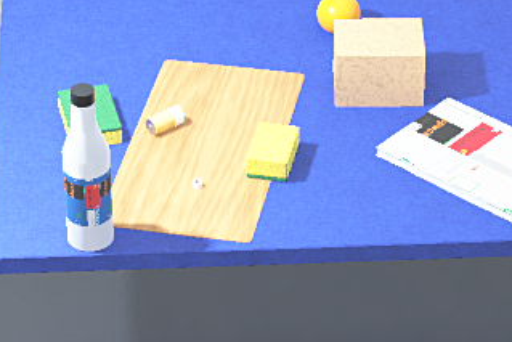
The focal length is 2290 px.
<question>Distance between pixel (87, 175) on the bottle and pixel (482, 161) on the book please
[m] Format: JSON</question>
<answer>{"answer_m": 0.55}</answer>
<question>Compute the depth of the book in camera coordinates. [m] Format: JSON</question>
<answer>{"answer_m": 3.05}</answer>
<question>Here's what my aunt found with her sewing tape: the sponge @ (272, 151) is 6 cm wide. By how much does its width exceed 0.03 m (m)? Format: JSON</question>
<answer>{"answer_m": 0.03}</answer>
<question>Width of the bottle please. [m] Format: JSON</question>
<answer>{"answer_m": 0.06}</answer>
